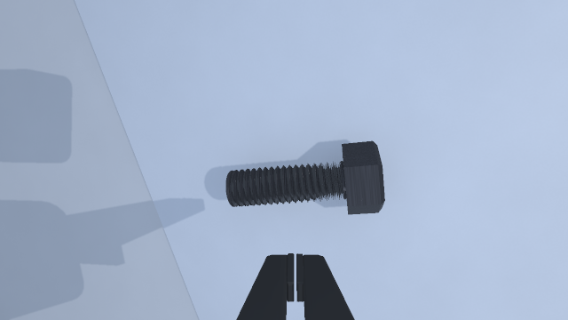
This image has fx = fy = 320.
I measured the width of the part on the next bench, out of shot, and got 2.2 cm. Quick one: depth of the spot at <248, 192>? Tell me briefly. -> The depth is 16 cm.
